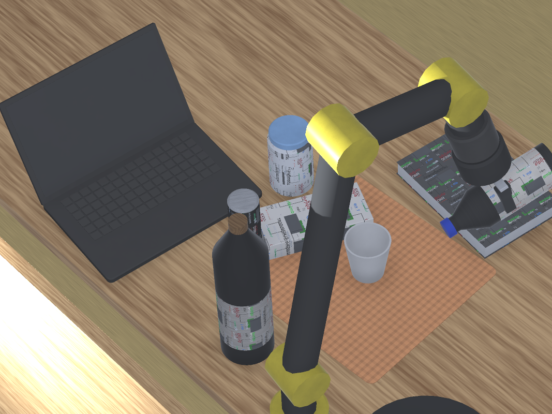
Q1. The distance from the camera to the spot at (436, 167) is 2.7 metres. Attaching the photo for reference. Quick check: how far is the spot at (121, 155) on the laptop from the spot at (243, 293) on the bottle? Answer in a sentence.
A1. I get 0.4 metres.

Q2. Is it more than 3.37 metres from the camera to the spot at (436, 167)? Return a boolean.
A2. false

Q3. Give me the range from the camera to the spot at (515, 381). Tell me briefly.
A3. Depth: 2.5 metres.

